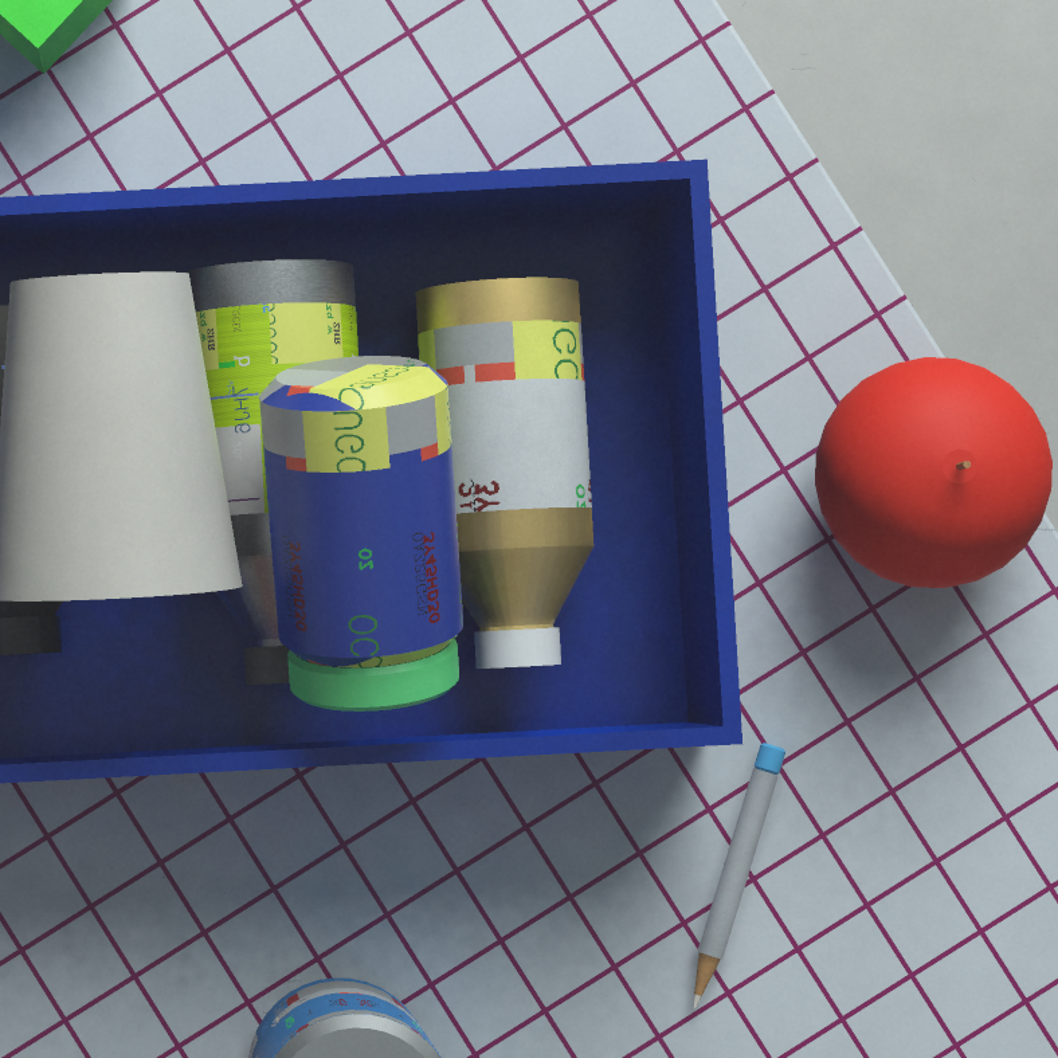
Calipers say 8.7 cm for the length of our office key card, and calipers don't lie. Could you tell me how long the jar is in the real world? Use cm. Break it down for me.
Depth ≈ 102.5 cm
Opposite edges: (351, 358), (374, 709)
Size in pixels = √((374 − 351)² + (709 − 358)²) = 352 px
Focal length ≈ 3100 px
Real size = depth × size in pixels ÷ focal length = 102.5 × 352 ÷ 3100 = 11.6 cm
